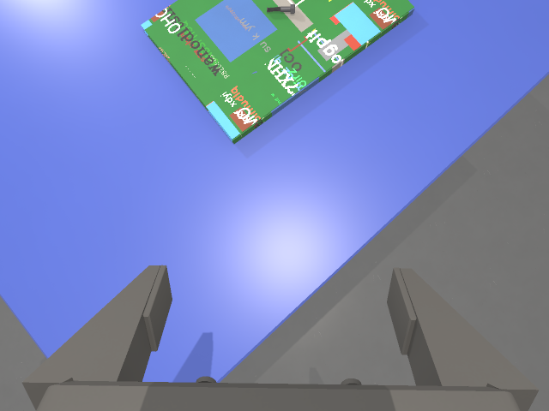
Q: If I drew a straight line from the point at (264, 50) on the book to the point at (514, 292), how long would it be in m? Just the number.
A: 1.138
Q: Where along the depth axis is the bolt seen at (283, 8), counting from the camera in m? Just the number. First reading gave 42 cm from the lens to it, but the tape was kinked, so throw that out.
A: 0.406
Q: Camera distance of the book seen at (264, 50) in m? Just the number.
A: 0.404
